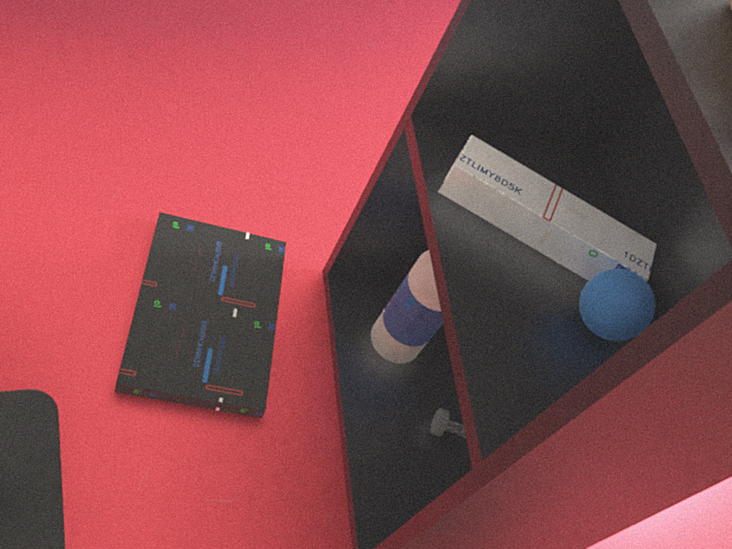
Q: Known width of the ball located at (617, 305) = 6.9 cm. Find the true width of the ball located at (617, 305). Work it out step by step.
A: True size = 6.9 cm (your figure)
So the width is 6.9 cm.
